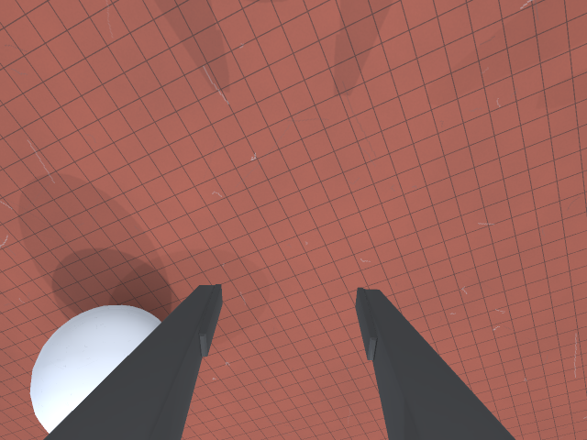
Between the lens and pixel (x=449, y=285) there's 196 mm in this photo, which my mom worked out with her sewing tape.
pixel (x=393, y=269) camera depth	192 mm
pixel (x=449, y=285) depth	196 mm
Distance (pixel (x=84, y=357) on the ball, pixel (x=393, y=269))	147 mm
